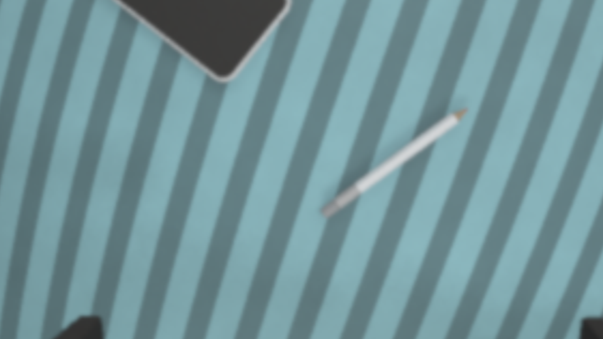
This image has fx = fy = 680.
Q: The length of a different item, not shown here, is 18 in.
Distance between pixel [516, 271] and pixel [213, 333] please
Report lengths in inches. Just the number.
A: 8.5
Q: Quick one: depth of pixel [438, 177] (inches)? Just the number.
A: 17.3
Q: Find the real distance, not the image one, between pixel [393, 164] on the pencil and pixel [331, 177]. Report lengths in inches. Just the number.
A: 1.6
